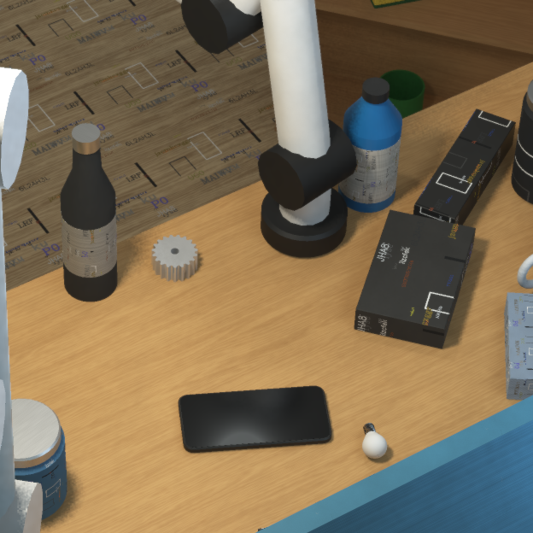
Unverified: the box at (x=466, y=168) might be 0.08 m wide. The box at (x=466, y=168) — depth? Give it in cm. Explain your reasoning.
Actual size ≈ 5.8 cm
Edge pixels: (445, 156), (488, 183)
Size in the image = √((488 - 445)² + (183 - 156)²) = 51 px
Focal length ≈ 2370 px
Depth = focal length · actual size / size in the image = 2370 · 5.8 / 51 = 269.5 cm
